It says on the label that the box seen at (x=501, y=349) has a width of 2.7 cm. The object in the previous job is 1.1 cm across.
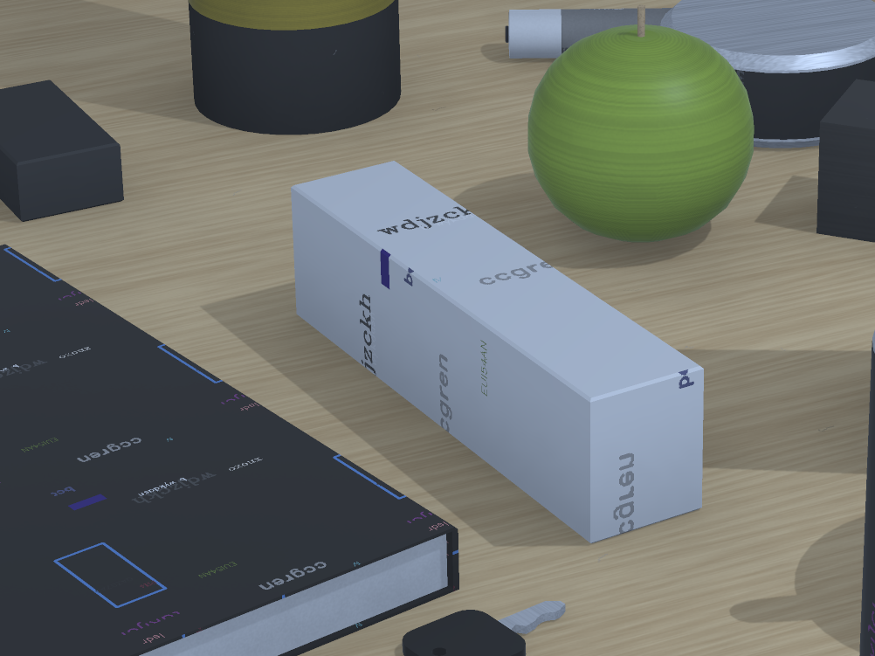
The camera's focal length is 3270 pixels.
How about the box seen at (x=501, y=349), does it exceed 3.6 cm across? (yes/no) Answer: No.
